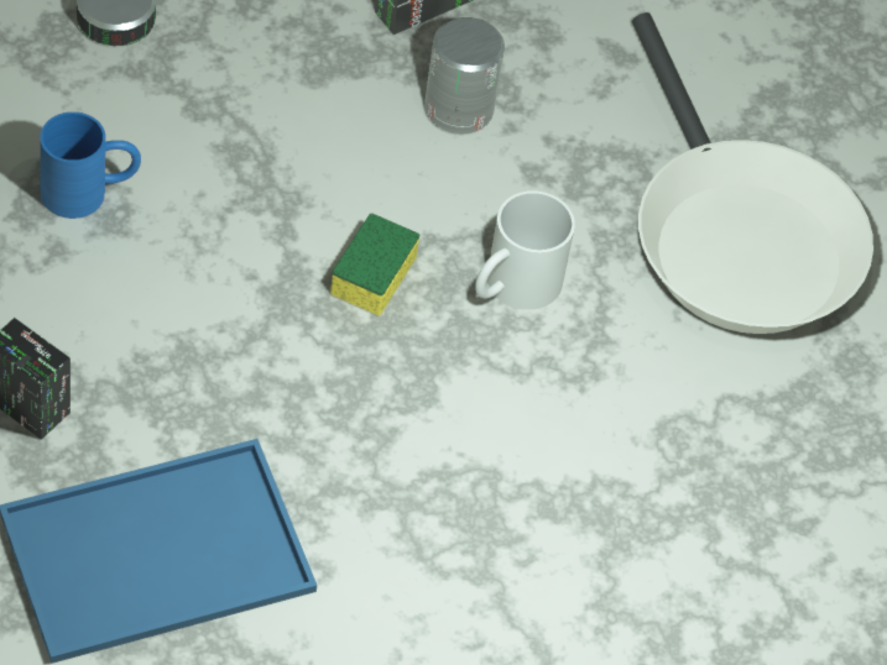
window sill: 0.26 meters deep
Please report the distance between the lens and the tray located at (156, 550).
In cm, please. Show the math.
Actual size ≈ 26.2 cm
Edges: (25, 584), (288, 513)
Size in the image = √((288 − 25)² + (584 − 513)²) = 272 px
Focal length ≈ 3240 px
Distance = focal length × actual size ÷ size in the image = 3240 × 26.2 ÷ 272 = 312.1 cm
